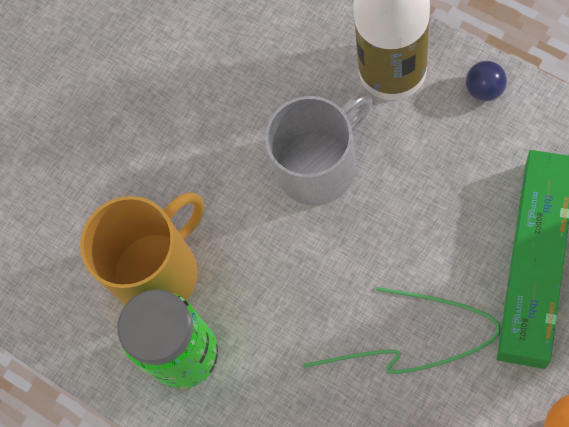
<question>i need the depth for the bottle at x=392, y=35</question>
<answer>93.8 cm, roughly.</answer>
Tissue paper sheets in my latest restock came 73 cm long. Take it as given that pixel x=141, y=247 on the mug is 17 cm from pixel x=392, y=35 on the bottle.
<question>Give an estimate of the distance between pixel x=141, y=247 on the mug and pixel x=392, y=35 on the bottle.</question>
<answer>Based on your figure, 17 cm.</answer>
